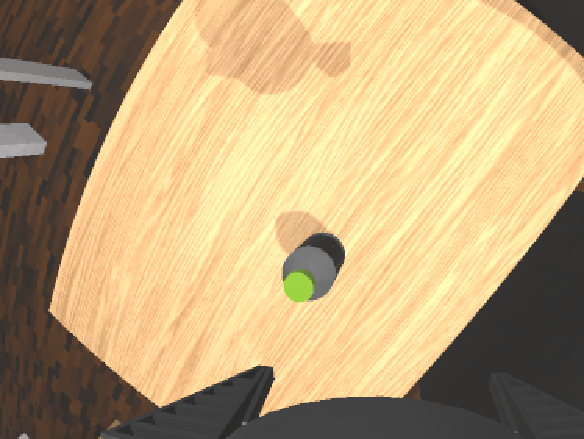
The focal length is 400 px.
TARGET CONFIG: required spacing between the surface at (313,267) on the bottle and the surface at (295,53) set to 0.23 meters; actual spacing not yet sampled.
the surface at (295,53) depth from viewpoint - 0.48 meters
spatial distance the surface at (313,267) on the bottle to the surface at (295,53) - 0.268 meters
